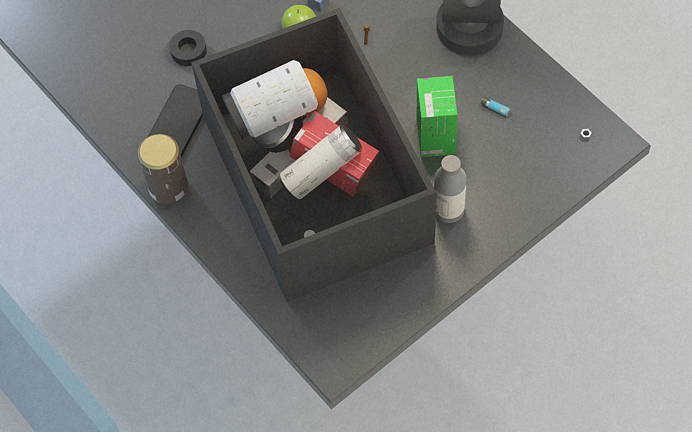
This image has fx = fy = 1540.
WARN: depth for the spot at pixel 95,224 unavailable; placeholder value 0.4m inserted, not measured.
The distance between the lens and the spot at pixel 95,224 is 3.4m.
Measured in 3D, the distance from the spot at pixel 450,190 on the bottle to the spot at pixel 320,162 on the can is 0.2m.
